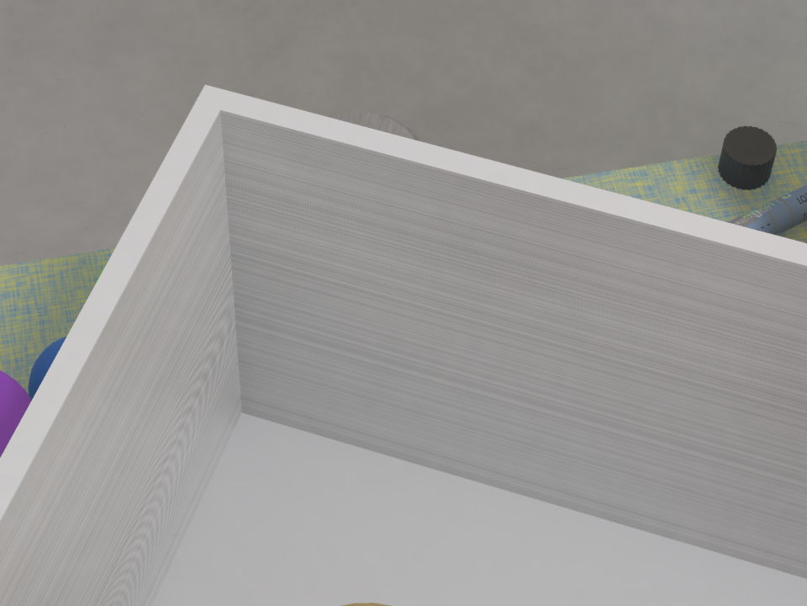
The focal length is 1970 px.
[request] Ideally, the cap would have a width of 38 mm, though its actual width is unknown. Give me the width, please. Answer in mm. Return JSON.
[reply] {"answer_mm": 28}
